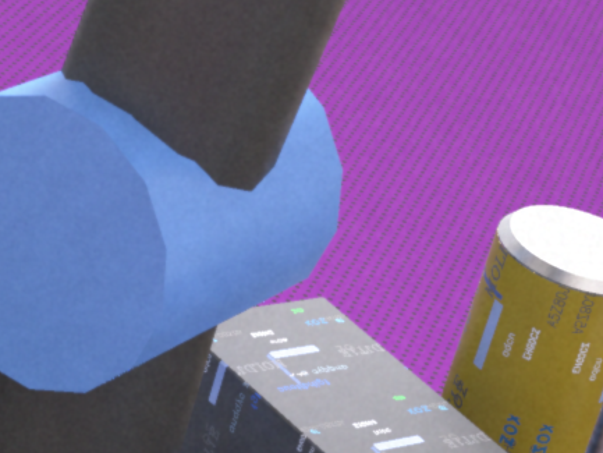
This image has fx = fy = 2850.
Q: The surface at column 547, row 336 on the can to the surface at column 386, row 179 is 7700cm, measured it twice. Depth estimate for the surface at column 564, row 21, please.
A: Approximately 432.8cm.
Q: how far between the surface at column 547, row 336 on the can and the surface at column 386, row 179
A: About 255.1cm, going by the photo. Is 7700cm a typo?
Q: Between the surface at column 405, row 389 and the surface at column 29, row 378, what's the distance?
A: Approximately 21cm.
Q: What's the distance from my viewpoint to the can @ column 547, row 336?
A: Approximately 109.6cm.
